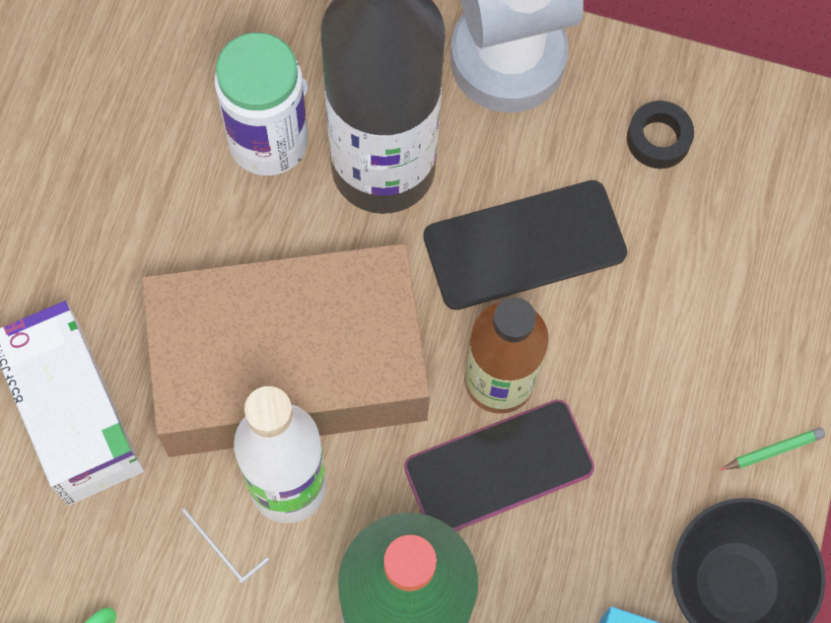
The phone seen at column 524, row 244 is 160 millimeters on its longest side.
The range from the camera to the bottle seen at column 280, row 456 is 1092 millimeters.
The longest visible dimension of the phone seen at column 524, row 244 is 160 millimeters.
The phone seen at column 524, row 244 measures 77 millimeters across.
